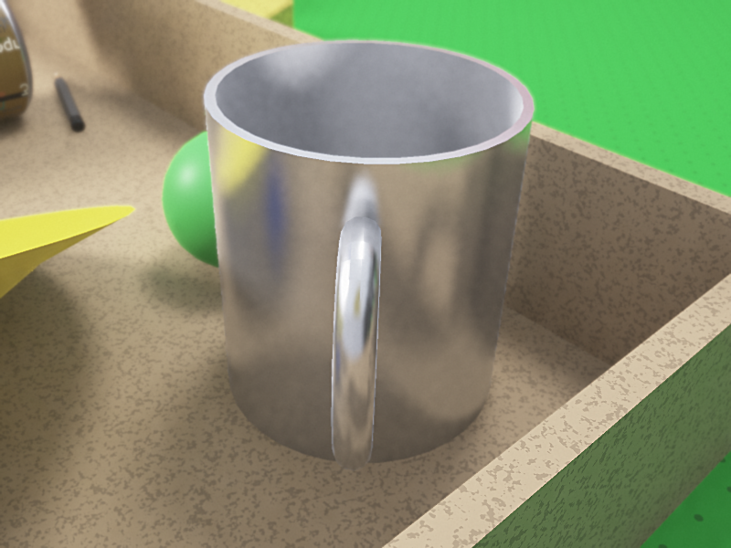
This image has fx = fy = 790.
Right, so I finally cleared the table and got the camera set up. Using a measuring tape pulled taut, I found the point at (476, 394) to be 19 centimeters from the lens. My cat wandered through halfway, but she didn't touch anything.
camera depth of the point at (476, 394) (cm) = 19
